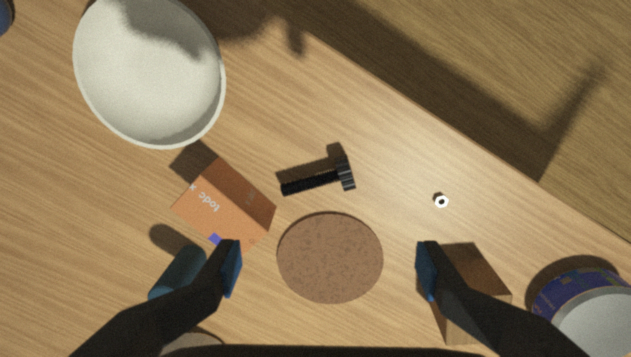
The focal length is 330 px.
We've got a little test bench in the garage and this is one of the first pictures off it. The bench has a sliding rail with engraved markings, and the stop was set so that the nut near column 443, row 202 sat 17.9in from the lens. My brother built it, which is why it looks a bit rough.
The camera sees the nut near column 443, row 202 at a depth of 17.9in.
